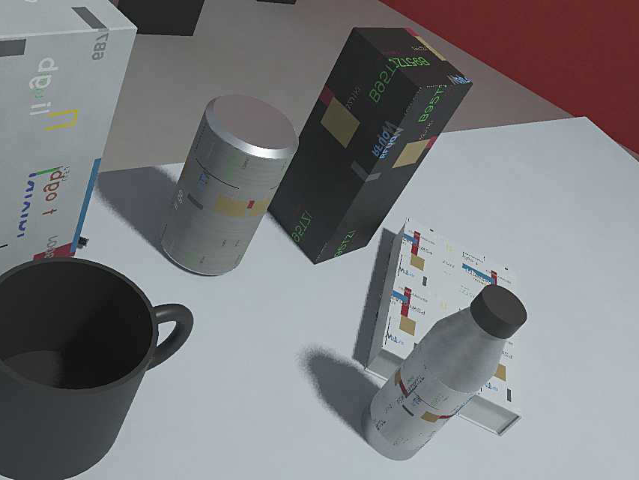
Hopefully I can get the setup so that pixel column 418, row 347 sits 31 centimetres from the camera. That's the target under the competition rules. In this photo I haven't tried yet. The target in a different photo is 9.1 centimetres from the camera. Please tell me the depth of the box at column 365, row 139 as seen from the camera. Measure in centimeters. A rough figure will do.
49

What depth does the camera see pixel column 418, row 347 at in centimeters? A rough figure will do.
42

